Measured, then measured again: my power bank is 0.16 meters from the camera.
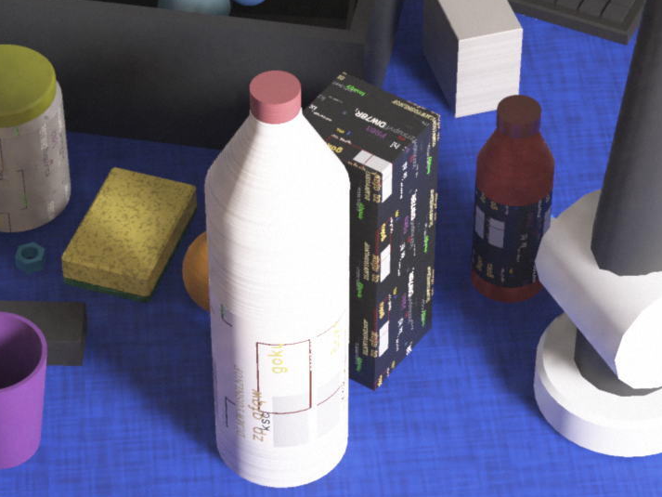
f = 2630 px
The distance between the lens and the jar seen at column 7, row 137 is 1.83 meters.
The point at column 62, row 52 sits 1.92 meters from the camera.
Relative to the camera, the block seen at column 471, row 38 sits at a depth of 1.94 meters.
